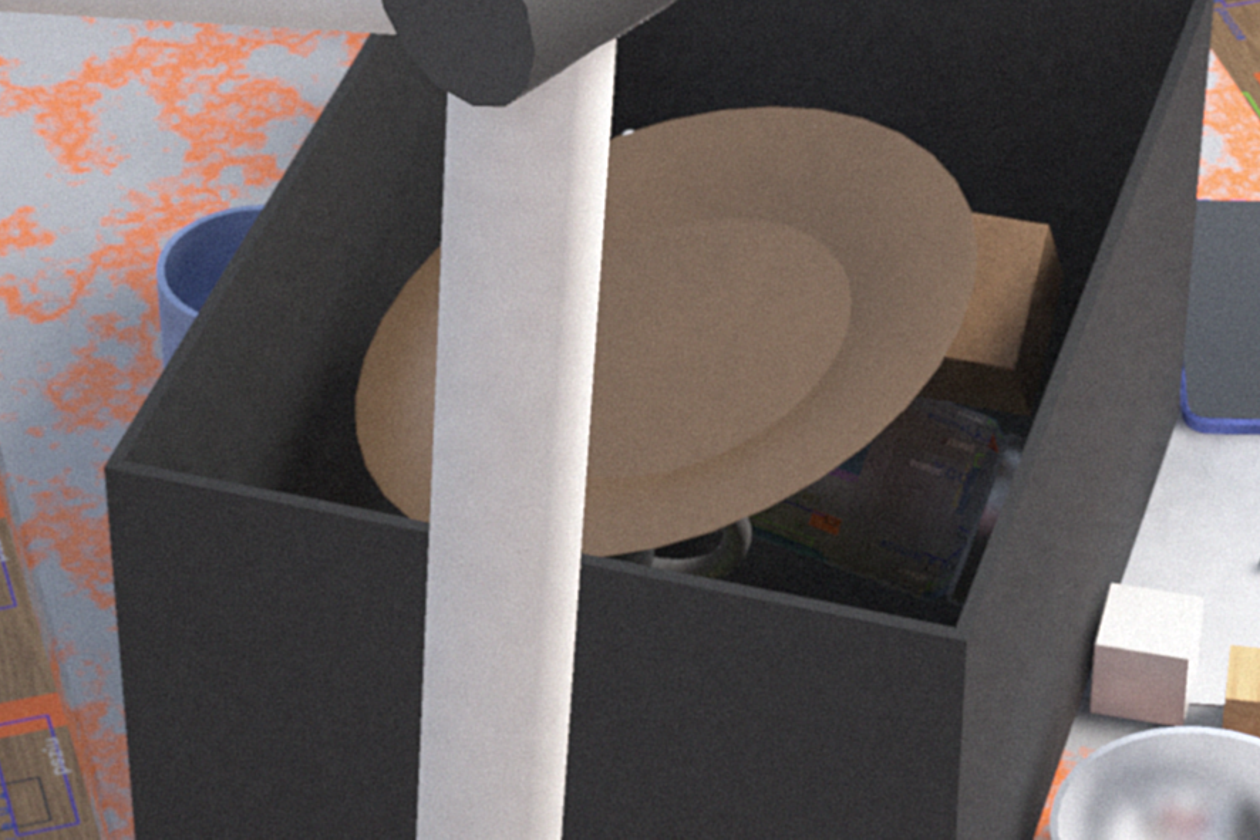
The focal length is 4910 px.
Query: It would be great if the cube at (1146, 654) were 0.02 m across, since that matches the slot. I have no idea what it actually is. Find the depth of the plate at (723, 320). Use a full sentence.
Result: Seen from the camera, the plate at (723, 320) lies at a depth of 1.79 m.
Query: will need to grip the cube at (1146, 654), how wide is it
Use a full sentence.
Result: For the cube at (1146, 654), the width is 0.04 m.
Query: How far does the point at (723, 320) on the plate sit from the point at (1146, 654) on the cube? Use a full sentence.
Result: The vector from the point at (1146, 654) on the cube to the point at (723, 320) on the plate has a length of 0.22 m.
